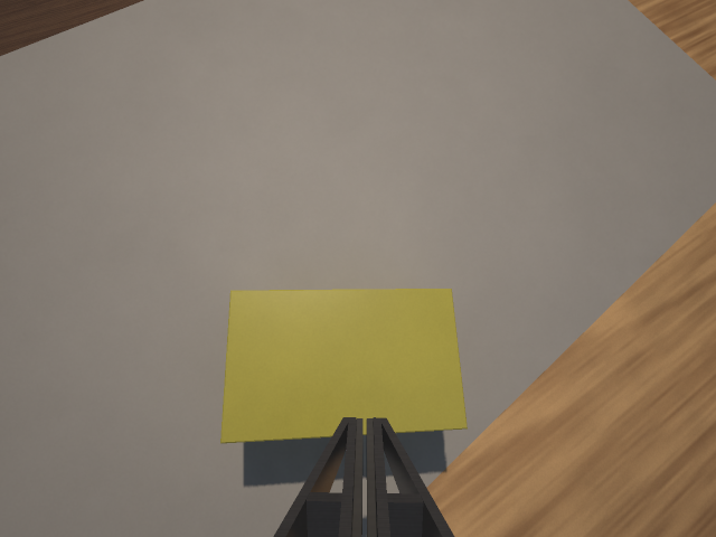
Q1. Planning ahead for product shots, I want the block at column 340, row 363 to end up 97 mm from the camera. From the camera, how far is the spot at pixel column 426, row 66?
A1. Approximately 242 mm.

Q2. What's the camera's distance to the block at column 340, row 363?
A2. Approximately 140 mm.

